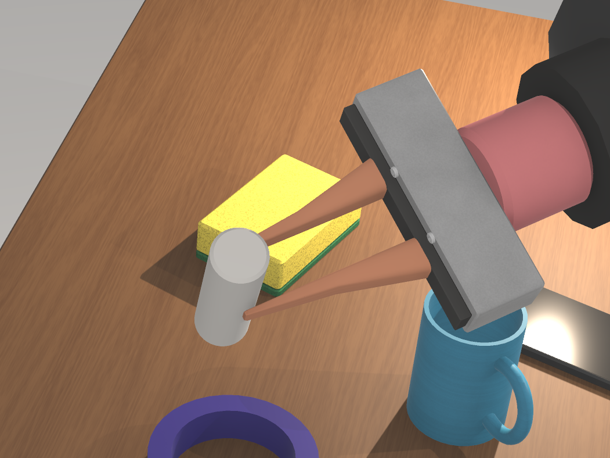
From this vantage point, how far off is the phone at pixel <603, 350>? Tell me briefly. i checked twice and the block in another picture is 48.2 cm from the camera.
Estimated at 121.5 cm.
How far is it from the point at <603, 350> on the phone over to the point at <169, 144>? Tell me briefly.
They're about 37.7 cm apart.
